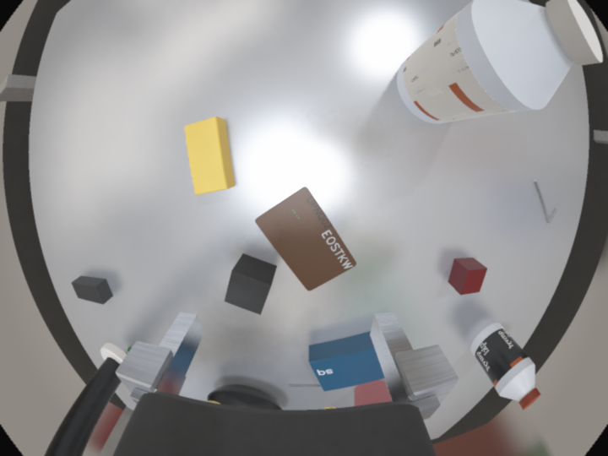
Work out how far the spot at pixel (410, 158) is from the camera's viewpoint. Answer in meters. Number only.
0.171
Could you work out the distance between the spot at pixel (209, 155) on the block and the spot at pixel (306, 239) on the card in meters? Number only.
0.106
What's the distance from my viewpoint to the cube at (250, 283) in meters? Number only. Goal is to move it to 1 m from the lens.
0.172
